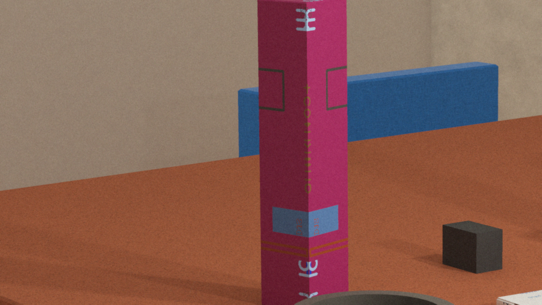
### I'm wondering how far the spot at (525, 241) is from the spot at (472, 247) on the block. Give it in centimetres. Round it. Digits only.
11

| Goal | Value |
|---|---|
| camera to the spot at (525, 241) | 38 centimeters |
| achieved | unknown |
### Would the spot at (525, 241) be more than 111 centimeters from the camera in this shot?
Yes

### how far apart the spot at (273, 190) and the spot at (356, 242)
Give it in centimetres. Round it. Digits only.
22

